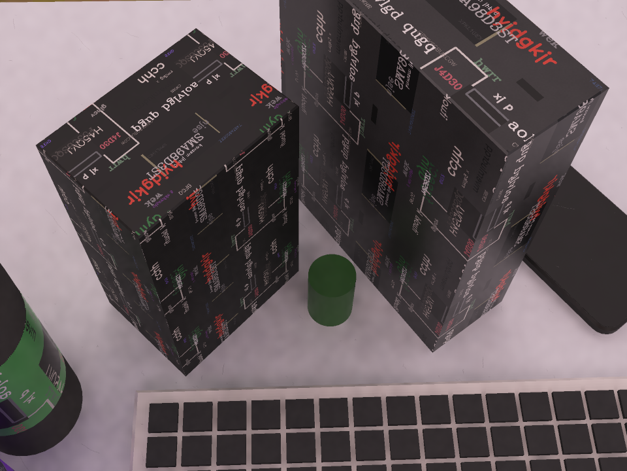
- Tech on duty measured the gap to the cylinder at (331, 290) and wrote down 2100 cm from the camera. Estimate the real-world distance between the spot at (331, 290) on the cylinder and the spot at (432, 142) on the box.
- 14 cm
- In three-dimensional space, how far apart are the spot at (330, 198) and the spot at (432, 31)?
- 17 cm
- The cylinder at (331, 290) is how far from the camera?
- 2100 cm can't be right. It looks like about 47 cm.
